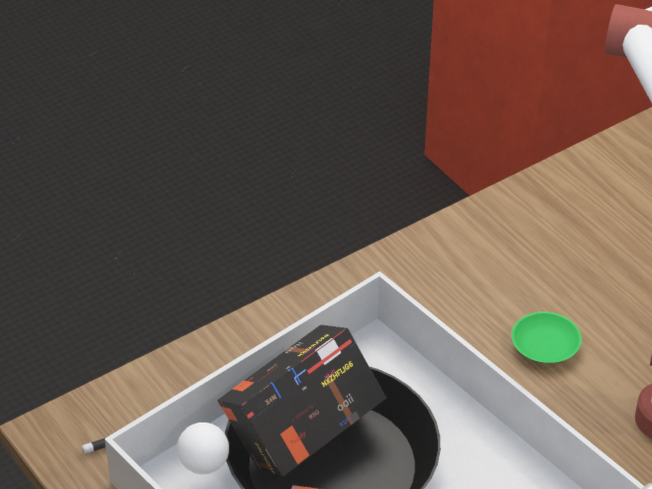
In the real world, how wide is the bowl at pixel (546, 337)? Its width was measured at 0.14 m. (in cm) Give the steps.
Actual size = 14.0 cm (from the question)
No estimate is needed, so the answer is 14.0 cm.
